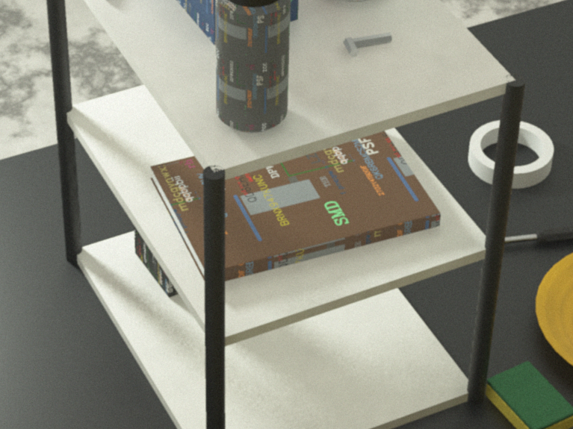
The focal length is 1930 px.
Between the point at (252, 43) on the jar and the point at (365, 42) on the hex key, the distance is 0.2m.
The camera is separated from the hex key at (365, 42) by 1.8m.
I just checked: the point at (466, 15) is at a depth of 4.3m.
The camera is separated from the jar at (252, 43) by 1.7m.
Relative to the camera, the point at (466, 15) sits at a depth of 4.3m.
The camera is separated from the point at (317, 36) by 1.9m.
